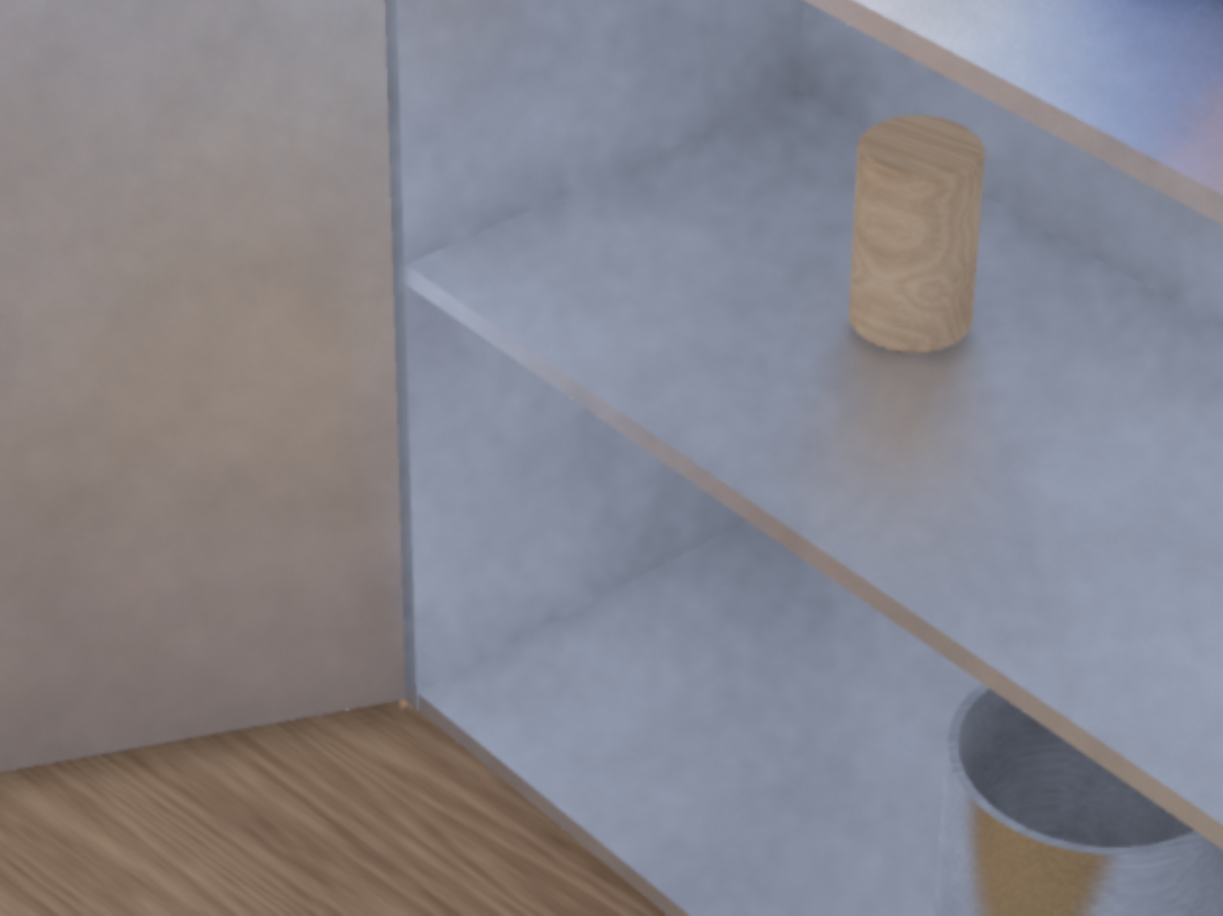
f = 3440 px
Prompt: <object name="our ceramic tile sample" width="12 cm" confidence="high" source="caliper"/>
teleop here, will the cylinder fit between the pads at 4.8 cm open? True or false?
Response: true

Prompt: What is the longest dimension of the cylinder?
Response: The longest visible dimension of the cylinder is 6.9 cm.

